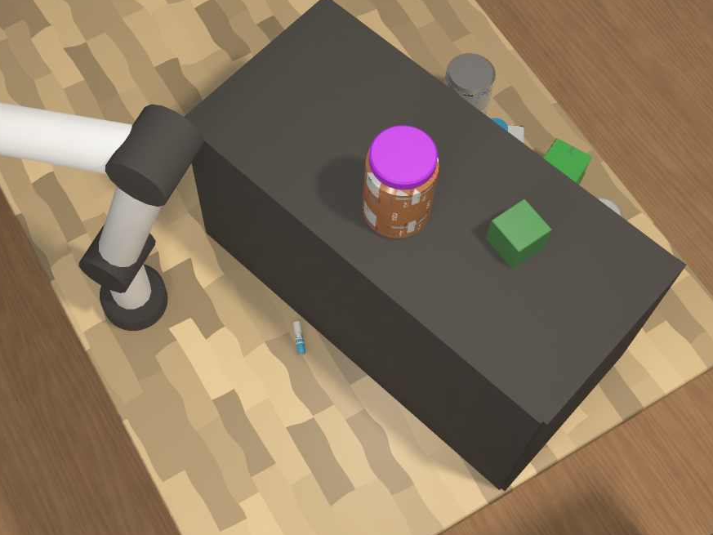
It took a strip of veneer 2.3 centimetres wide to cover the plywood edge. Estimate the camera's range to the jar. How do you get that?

Physical size ≈ 7.1 cm
Edge pixels: (364, 177), (435, 186)
Apparent size = √((435 − 364)² + (186 − 177)²) = 72 px
Focal length ≈ 1110 px
Distance = focal length × physical size / apparent size = 1110 × 7.1 / 72 = 109.5 cm
